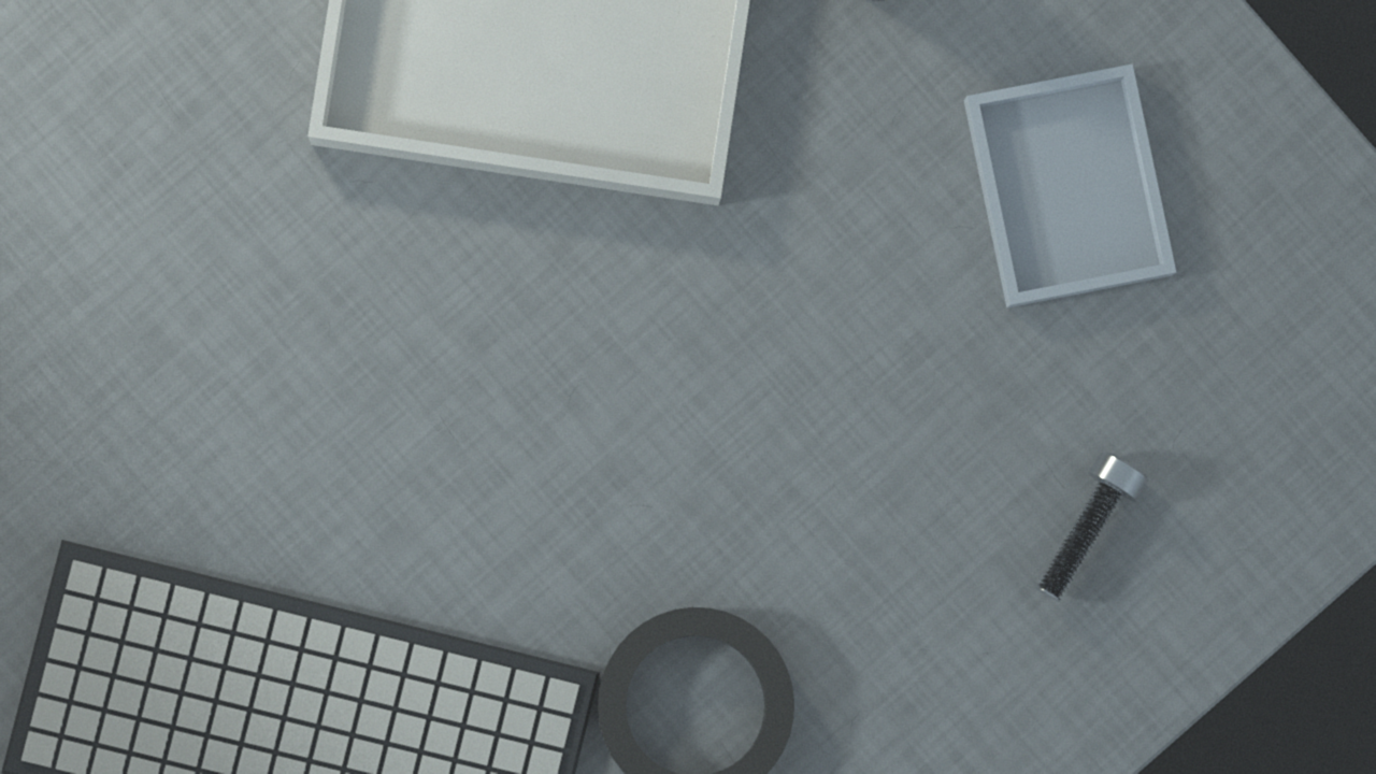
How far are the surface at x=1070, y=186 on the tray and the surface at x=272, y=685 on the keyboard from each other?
0.52 metres

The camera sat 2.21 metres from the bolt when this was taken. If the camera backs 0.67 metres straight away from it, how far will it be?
2.88 metres

